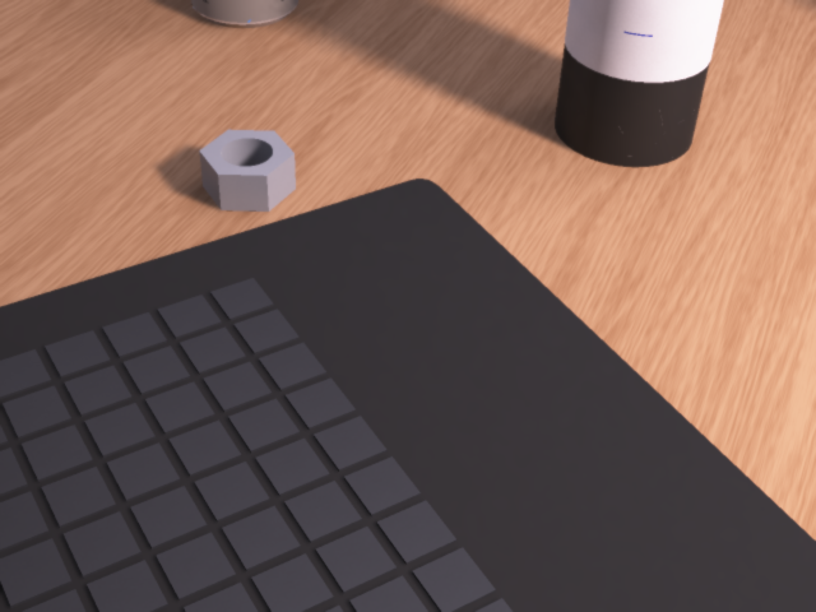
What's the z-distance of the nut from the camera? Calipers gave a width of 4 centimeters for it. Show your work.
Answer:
Physical size = 4.0 cm (given)
Edges: (202, 170), (295, 170)
Apparent size = 295 - 202 = 93 px
Focal length ≈ 1180 px
Distance = focal length × physical size / apparent size = 1180 × 4.0 / 93 = 50.8 cm
